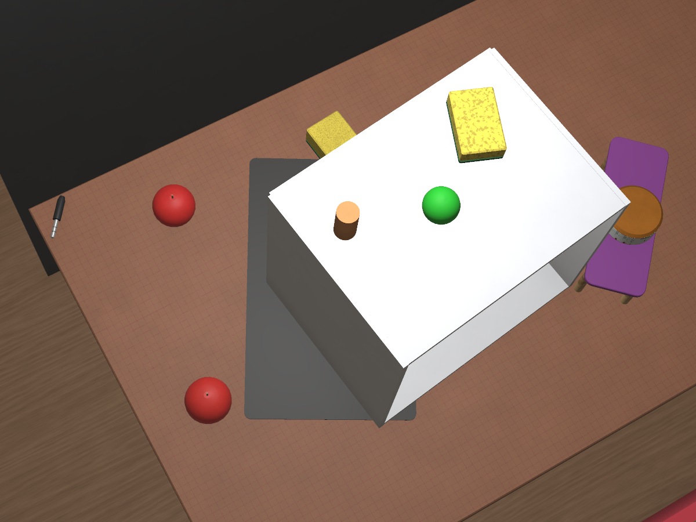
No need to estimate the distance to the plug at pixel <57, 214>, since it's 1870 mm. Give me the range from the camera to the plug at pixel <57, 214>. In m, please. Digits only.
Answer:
1.87
